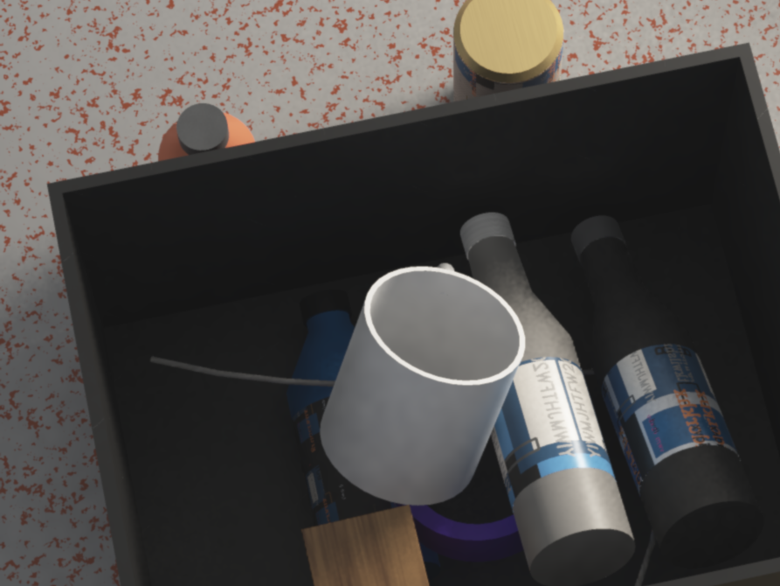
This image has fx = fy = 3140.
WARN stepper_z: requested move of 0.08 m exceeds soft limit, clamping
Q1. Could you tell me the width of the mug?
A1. Around 0.09 m

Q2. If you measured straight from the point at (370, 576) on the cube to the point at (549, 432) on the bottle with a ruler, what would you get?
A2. Around 0.13 m

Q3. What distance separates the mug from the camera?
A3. Around 1.71 m

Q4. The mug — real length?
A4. Around 0.13 m

